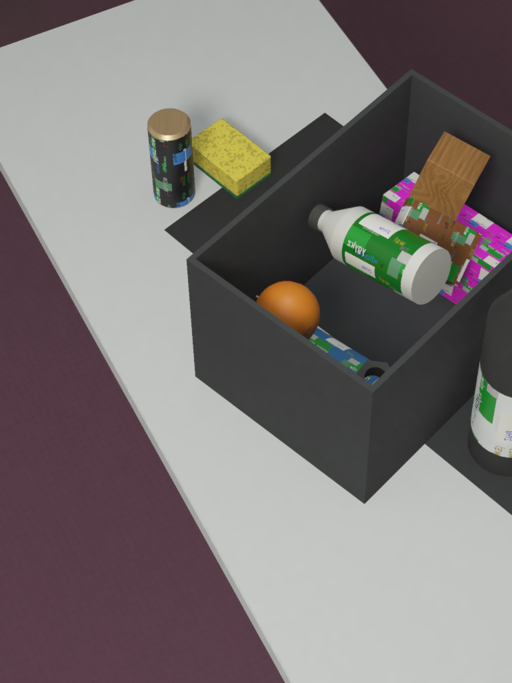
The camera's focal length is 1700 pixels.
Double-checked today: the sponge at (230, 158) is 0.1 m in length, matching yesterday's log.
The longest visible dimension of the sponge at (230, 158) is 0.1 m.
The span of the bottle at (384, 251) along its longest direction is 0.18 m.
